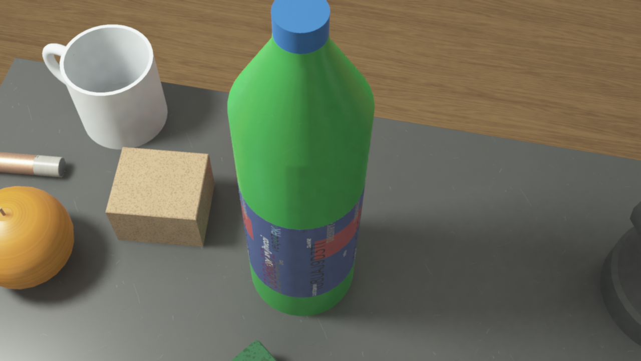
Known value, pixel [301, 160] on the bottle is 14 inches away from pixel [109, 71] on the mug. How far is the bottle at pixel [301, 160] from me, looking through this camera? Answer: ~16.2 inches.
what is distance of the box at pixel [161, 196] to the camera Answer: ~23.8 inches.
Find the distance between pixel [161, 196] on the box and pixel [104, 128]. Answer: ~3.9 inches.
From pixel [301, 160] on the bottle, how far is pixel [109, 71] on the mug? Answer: 14 inches.
